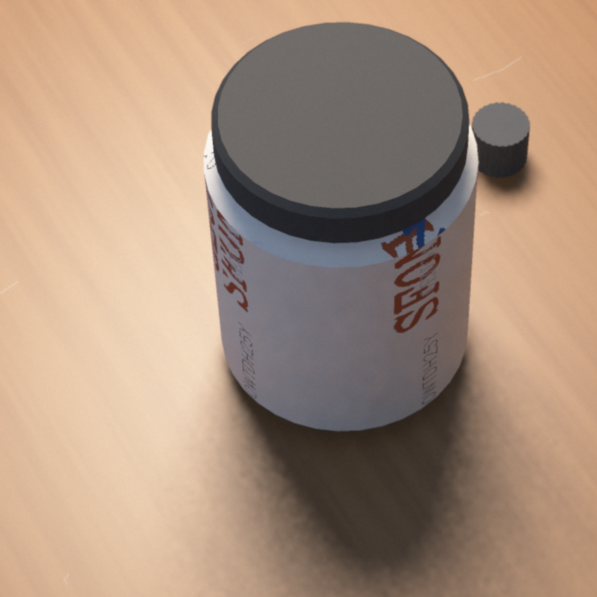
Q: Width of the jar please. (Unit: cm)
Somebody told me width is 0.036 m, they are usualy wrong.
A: ~7.6cm.
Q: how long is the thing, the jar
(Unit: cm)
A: ~12.7cm.
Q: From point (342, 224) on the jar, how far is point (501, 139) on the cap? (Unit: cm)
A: ~14.7cm.
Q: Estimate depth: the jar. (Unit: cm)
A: ~57.7cm.
